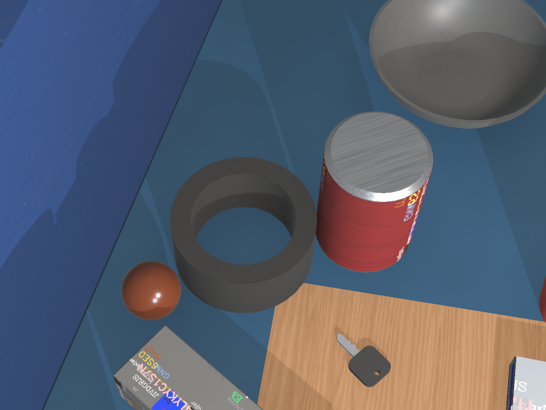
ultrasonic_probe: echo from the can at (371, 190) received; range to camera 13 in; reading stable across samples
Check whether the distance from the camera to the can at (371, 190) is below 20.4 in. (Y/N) Y.
